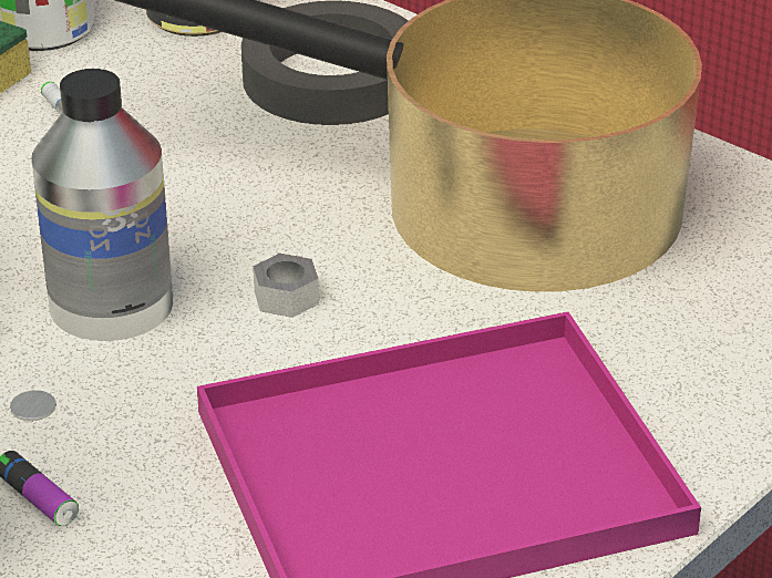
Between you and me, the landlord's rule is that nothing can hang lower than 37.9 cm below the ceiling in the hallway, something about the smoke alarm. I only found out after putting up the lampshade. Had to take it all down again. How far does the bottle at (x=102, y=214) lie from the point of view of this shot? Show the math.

True size ≈ 6.4 cm
Edge pixels: (38, 211), (163, 197)
Apparent size = sqrt((163 - 38)^2 + (211 - 197)^2) = 126 px
Focal length ≈ 2250 px
Depth = focal length * true size / apparent size = 2250 * 6.4 / 126 = 114.3 cm
